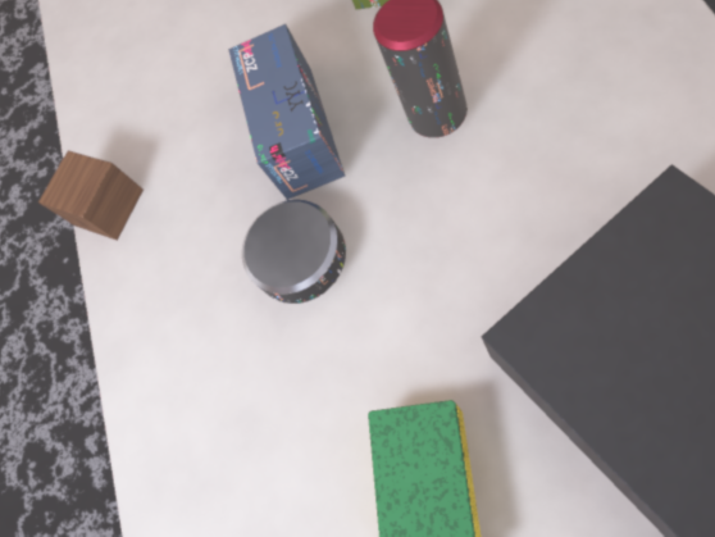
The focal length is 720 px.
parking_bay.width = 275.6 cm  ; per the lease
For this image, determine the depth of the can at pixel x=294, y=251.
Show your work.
Real size ≈ 8.3 cm
Edges: (258, 287), (330, 215)
Apparent size = √((330 - 258)² + (287 - 215)²) = 102 px
Distance from the camera = focal length × real size / apparent size = 720 × 8.3 / 102 = 58.6 cm
